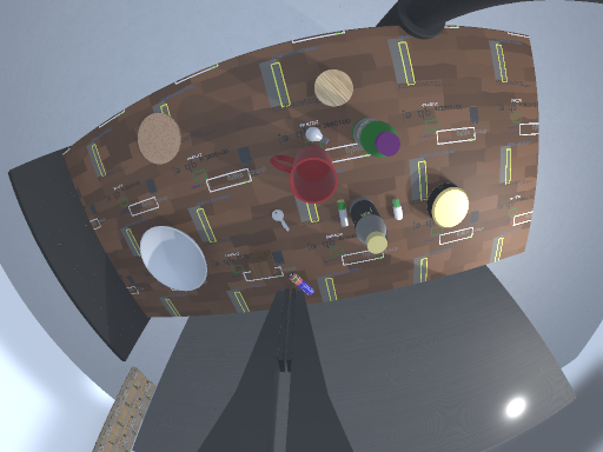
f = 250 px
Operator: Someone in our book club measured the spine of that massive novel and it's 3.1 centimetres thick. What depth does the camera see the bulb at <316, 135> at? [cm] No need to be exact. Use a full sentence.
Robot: Seen from the camera, the bulb at <316, 135> lies at a depth of 39 centimetres.
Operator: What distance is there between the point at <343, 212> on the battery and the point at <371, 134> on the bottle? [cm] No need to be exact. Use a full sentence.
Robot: The point at <343, 212> on the battery and the point at <371, 134> on the bottle are 18 centimetres apart.
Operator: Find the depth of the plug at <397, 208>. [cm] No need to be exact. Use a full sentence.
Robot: The plug at <397, 208> has a depth from the camera of 45 centimetres.
